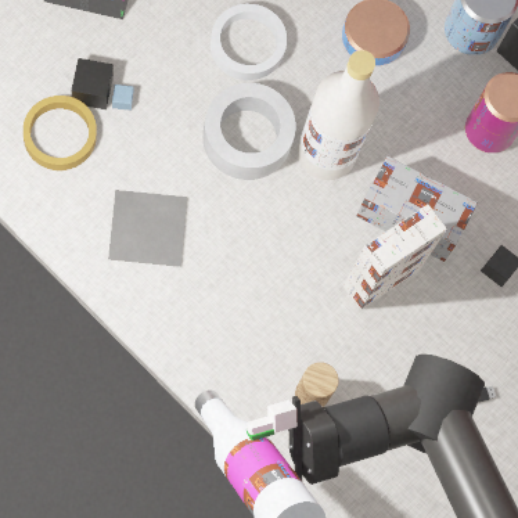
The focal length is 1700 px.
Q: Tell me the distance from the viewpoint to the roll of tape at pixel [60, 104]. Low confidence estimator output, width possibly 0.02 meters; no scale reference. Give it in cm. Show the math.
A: Real size ~ 9.4 cm
Edges: (22, 132), (96, 132)
Size in pixels = 96 - 22 = 74 px
Depth = focal length * real size / size in pixels = 1700 * 9.4 / 74 = 215.9 cm
